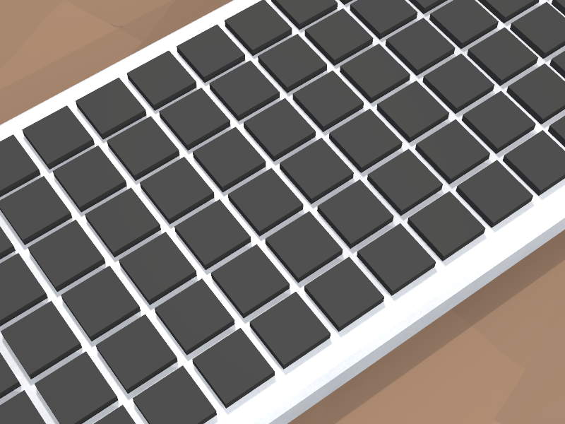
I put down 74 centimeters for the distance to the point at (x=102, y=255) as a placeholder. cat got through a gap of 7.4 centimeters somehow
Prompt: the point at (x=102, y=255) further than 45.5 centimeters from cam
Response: No.

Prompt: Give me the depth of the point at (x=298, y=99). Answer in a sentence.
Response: The z-distance from the camera to the point at (x=298, y=99) is 33.2 centimeters.

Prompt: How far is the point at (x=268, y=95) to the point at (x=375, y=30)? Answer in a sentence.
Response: Taking depth into account, the point at (x=268, y=95) and the point at (x=375, y=30) are 4.5 centimeters apart.

